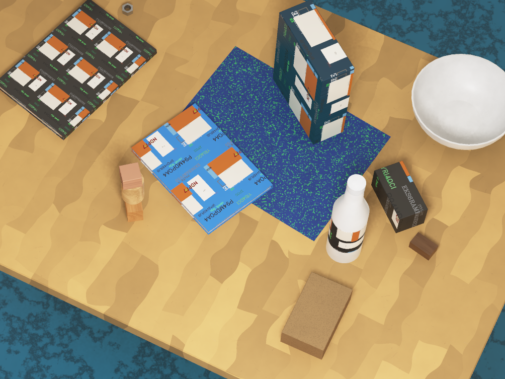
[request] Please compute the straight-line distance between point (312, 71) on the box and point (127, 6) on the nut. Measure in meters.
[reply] 0.45m
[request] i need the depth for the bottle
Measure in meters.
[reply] 2.67m
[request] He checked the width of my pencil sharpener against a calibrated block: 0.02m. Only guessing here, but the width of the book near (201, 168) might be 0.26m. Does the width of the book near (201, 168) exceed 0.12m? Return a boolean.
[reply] true
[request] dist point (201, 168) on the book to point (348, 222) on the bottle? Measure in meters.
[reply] 0.32m
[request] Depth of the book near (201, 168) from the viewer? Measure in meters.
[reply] 2.86m
